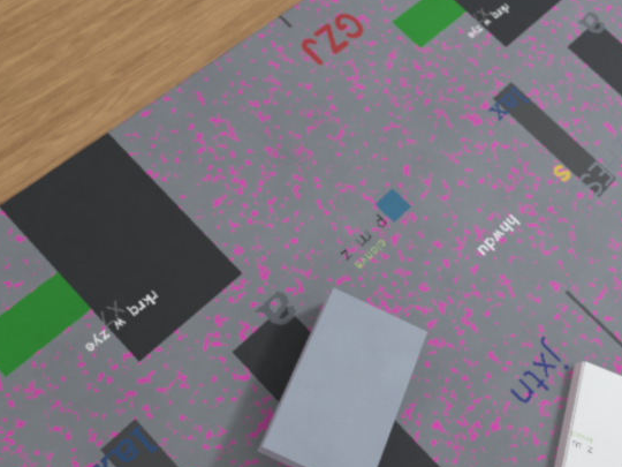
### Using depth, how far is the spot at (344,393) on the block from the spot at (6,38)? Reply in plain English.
As the crow flies, the spot at (344,393) on the block to the spot at (6,38) is 0.992 metres.

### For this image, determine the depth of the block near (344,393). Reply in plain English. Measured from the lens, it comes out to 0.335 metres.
Along the camera's viewing axis, the block near (344,393) is 0.335 metres out.

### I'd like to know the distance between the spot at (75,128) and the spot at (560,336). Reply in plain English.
A straight line from the spot at (75,128) to the spot at (560,336) would be 0.869 metres long.

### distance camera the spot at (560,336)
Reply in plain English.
The spot at (560,336) sits 0.394 metres from the camera.

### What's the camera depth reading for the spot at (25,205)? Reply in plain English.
The z-distance from the camera to the spot at (25,205) is 0.374 metres.

